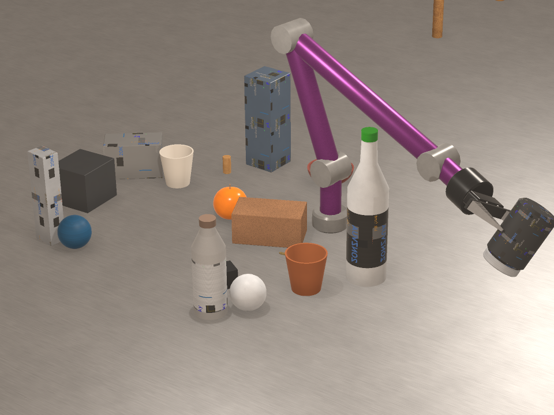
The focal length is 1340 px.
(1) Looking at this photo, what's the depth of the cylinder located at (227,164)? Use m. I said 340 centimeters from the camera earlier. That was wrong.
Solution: 2.91 m.
